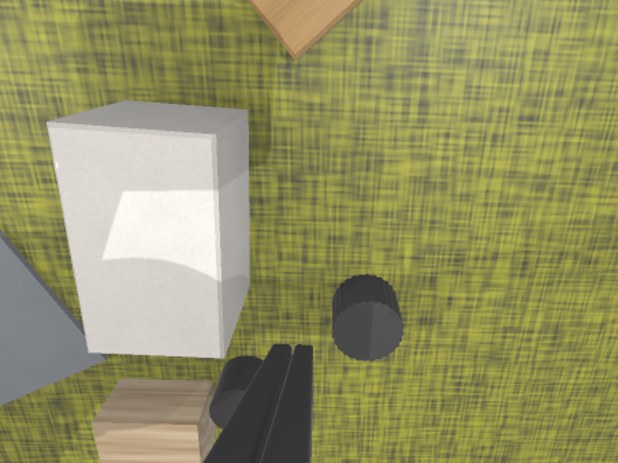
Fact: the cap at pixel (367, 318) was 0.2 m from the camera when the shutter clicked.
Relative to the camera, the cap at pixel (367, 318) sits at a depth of 0.2 m.
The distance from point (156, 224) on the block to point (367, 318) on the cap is 0.098 m.
